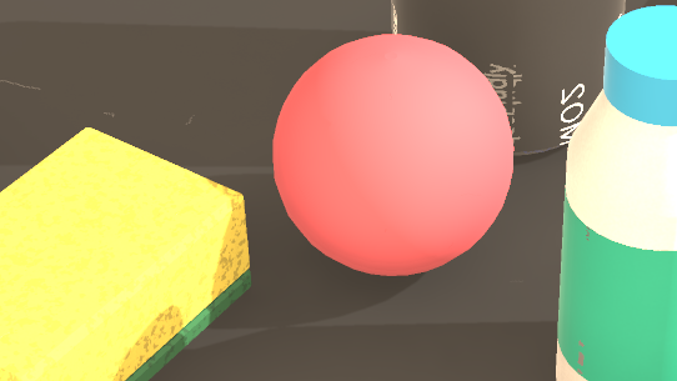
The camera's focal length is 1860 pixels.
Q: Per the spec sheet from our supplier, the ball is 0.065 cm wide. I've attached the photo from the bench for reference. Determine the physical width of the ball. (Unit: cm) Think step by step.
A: 0.065 cm can't be right, so I'll go by the picture.
Distance ≈ 50.3 cm
Edges: (272, 154), (512, 154)
Span in the image = 512 - 272 = 240 px
Physical span = distance · span in the image / focal length = 50.3 · 240 / 1860 = 6.5 cm
